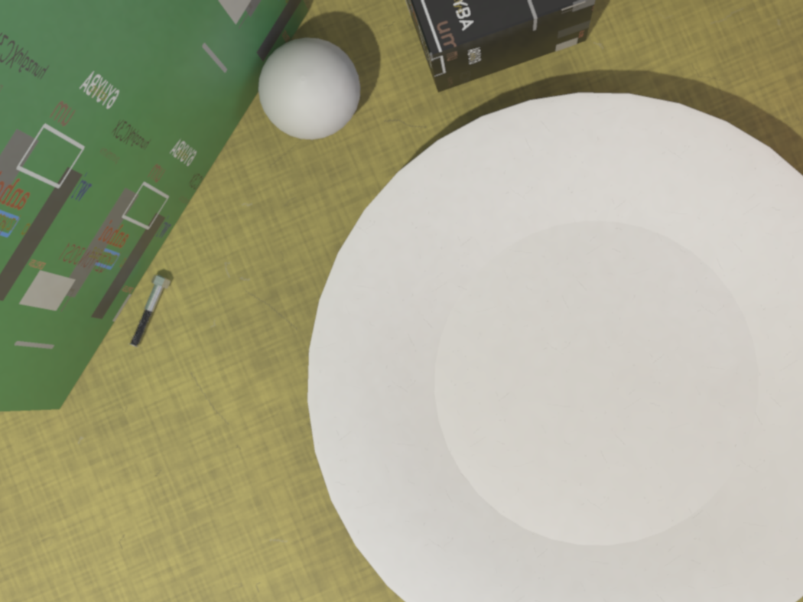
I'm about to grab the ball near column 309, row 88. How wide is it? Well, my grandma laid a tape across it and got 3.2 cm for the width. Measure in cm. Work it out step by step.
Physical span = 3.2 cm (from the question)
Answer: 3.2 cm
